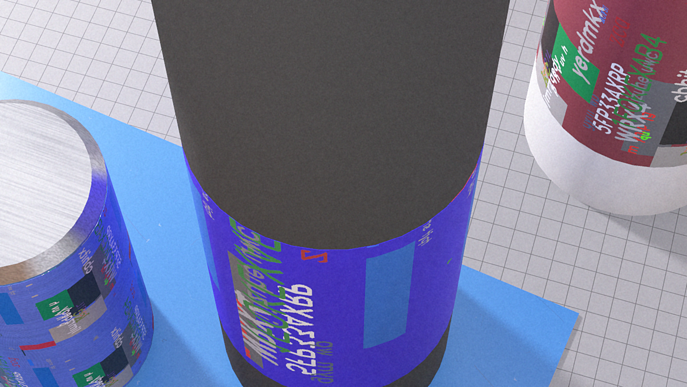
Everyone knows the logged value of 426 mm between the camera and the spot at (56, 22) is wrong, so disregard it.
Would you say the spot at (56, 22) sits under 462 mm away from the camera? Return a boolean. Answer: false
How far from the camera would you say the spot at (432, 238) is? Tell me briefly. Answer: Seen from the camera, the spot at (432, 238) lies at a depth of 369 mm.
